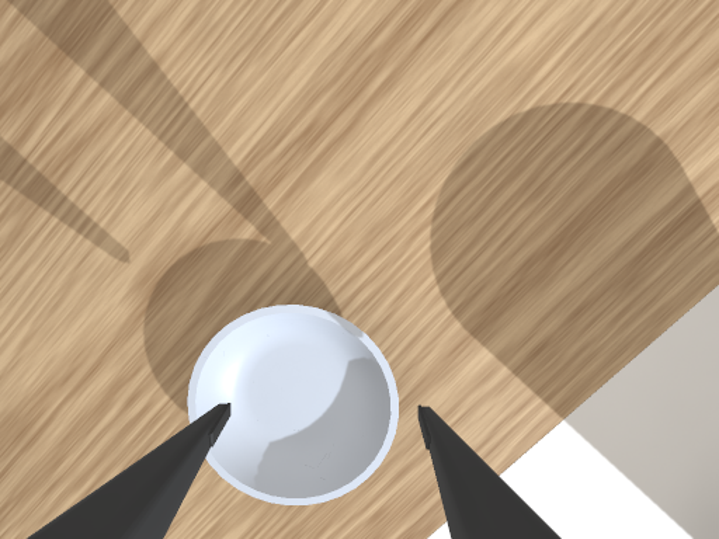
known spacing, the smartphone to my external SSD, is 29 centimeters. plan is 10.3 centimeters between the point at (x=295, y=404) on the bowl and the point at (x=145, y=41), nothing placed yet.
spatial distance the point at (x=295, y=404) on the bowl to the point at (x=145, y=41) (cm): 15.1
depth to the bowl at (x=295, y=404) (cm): 18.6
